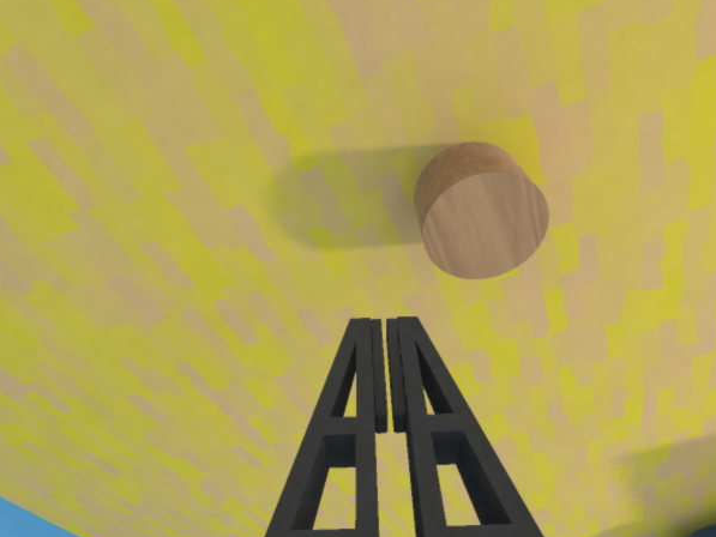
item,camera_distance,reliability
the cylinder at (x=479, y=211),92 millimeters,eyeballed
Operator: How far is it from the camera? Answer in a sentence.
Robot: The camera is separated from the cylinder at (x=479, y=211) by 124 millimeters.
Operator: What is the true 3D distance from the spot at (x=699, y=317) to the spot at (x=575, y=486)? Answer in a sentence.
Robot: Between the spot at (x=699, y=317) and the spot at (x=575, y=486), the distance is 159 millimeters.
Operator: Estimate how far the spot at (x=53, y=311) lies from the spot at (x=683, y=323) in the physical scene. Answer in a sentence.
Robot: Taking depth into account, the spot at (x=683, y=323) and the spot at (x=53, y=311) are 289 millimeters apart.
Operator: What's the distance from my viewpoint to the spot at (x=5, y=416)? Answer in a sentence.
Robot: The distance between the lens and the spot at (x=5, y=416) is 232 millimeters.
